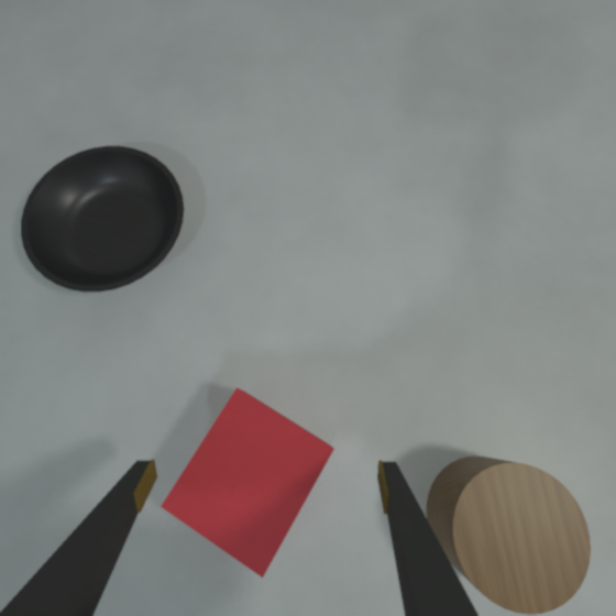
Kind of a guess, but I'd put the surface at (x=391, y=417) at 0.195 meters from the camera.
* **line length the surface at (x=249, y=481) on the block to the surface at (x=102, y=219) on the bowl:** 0.146 meters
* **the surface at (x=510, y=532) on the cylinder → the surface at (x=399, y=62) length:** 0.24 meters
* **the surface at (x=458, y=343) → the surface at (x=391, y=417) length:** 0.047 meters
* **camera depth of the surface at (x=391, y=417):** 0.187 meters
